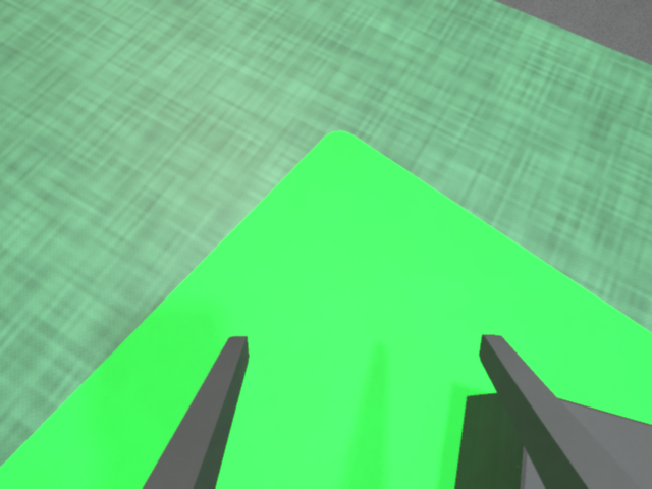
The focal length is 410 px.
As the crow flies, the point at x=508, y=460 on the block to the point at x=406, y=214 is 13.4 centimetres.
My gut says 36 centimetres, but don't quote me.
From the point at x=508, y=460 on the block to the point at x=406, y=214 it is 13.4 centimetres.
